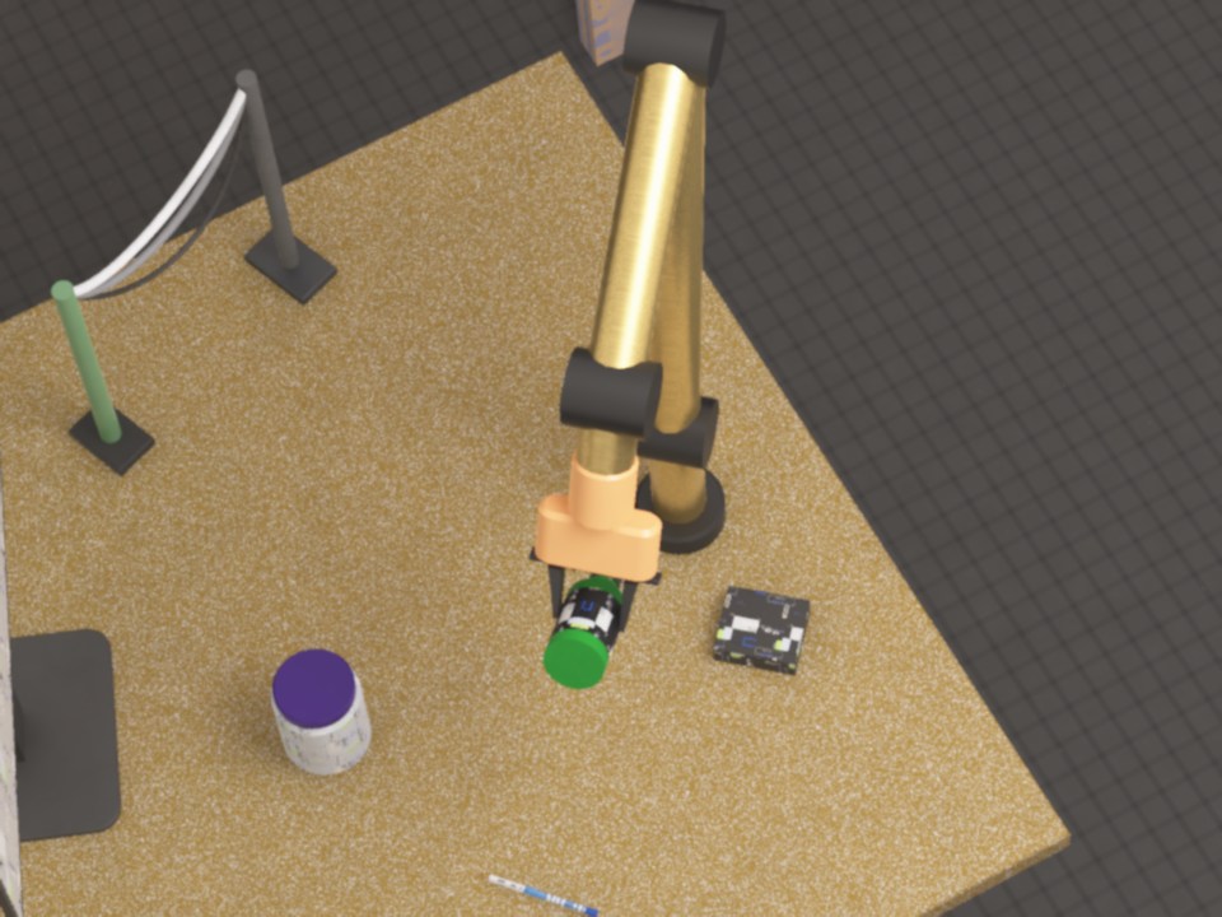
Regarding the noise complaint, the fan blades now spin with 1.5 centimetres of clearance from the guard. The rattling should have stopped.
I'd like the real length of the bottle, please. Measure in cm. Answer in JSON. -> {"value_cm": 11}
